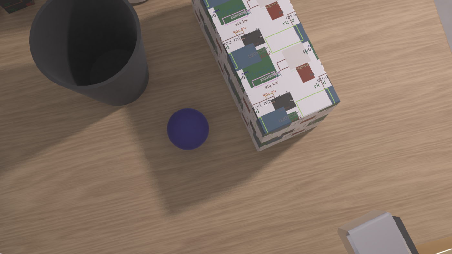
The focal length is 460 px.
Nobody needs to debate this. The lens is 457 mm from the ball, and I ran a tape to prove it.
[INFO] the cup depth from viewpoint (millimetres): 494
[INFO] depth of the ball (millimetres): 457
